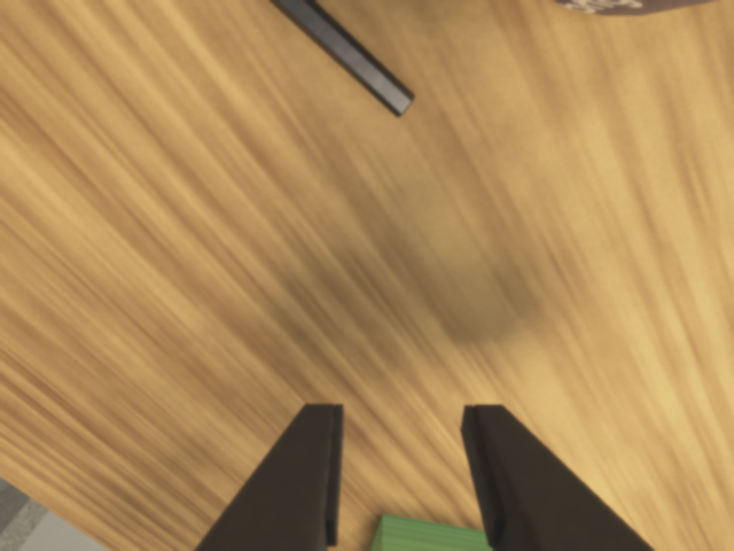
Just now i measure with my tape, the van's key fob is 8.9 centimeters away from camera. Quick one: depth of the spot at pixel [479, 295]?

Somewhere near 12.3 centimeters.

